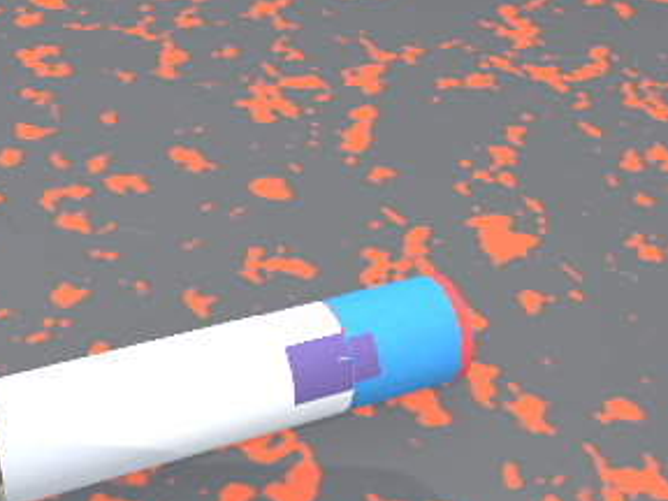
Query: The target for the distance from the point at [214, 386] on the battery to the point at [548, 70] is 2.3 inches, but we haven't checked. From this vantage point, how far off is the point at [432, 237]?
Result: 5 inches
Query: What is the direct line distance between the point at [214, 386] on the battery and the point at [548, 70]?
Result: 3.1 inches
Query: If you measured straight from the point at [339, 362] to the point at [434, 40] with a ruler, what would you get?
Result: 2.7 inches
